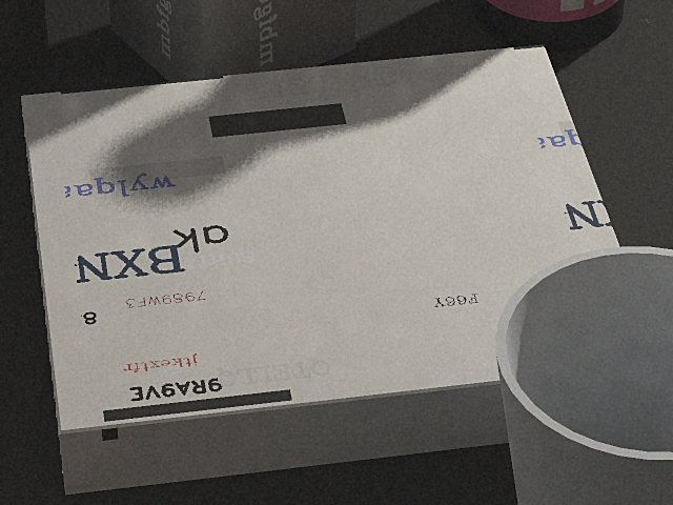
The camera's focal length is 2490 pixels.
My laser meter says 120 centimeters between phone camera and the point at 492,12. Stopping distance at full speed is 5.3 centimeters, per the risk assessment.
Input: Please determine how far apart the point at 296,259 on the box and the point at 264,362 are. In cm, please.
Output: 6.2 centimeters
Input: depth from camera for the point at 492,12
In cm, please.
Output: 120 centimeters
